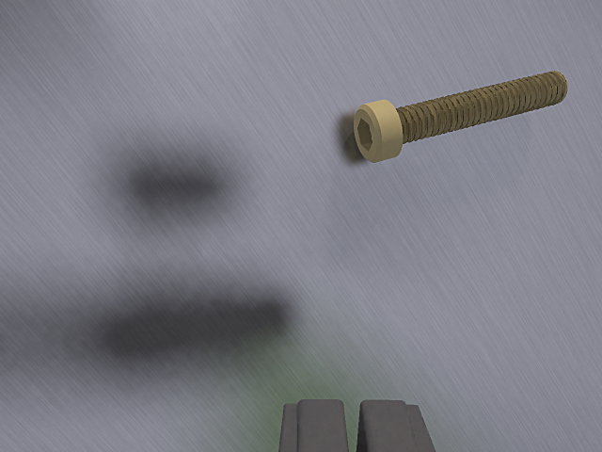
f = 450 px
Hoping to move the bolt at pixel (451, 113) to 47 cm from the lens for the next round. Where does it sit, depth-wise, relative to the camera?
12 cm
